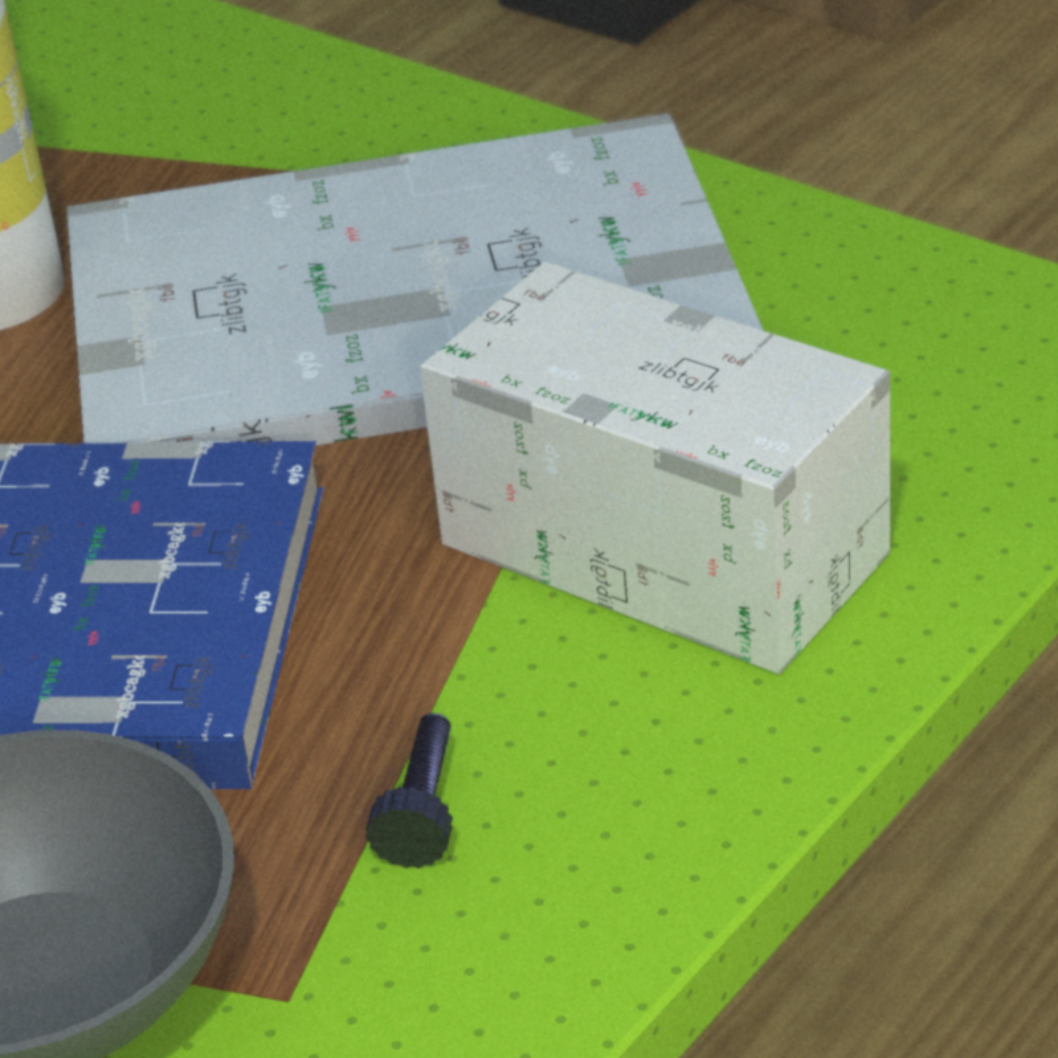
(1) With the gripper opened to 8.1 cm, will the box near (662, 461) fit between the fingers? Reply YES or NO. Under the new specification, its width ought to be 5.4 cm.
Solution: NO.
